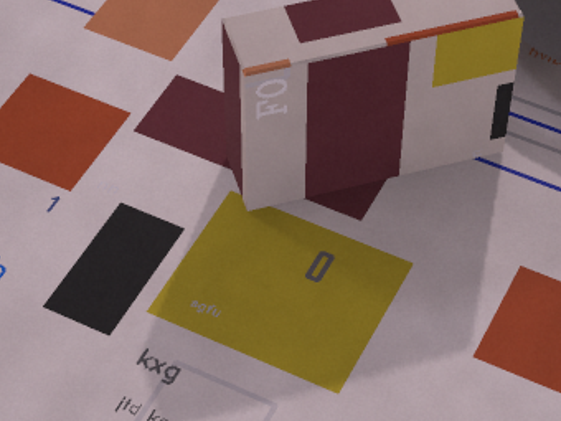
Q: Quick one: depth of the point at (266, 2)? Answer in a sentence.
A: The range from the camera to the point at (266, 2) is 23.5 inches.
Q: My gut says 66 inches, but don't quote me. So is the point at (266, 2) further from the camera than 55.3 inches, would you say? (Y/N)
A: N
